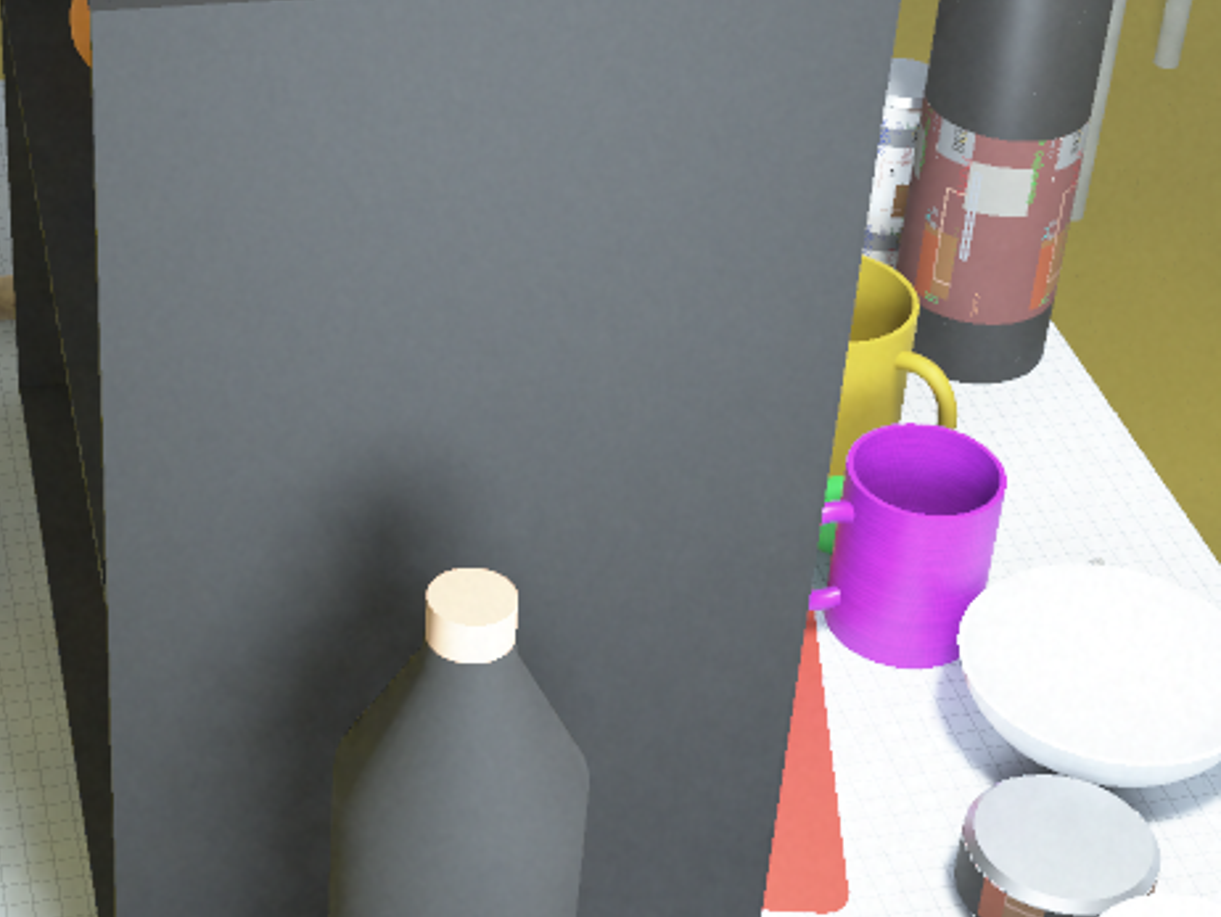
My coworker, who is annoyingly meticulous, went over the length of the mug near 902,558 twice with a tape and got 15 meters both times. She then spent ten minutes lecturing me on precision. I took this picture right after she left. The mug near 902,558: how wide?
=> 0.07 meters.
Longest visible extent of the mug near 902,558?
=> 15 meters can't be right. It looks like about 0.12 meters.
